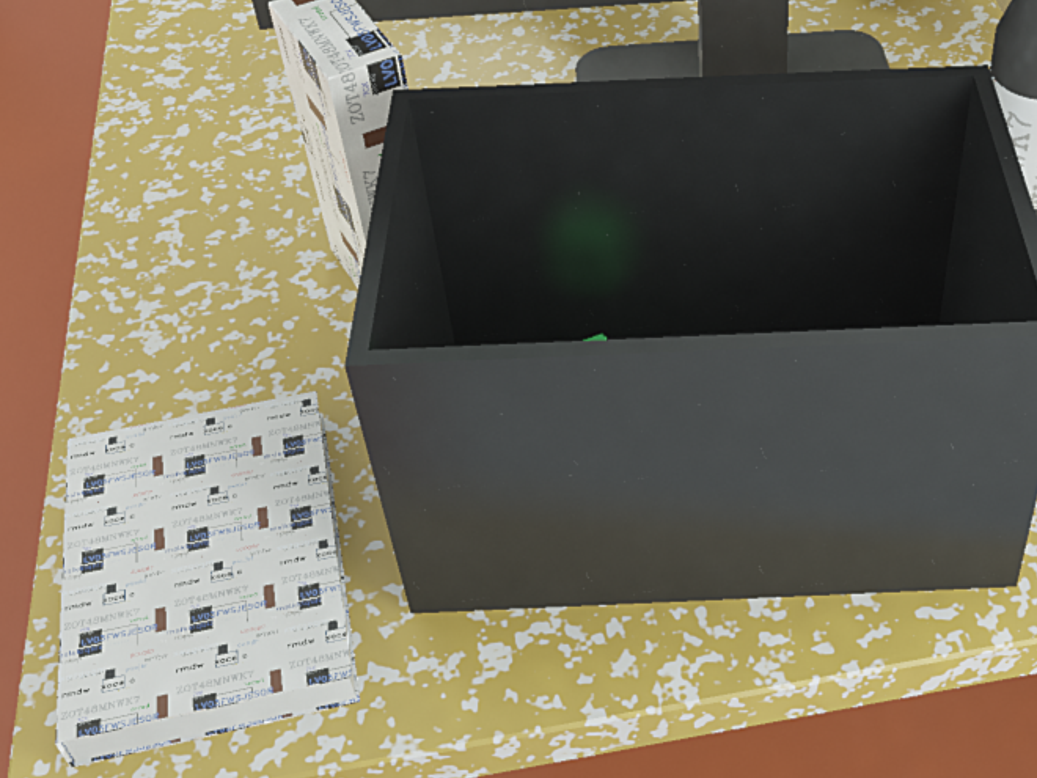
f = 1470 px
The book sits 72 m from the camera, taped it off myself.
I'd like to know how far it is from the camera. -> That 72 m doesn't fit this picture. I'd estimate 71.5 cm.
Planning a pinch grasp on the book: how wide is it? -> 13.3 cm
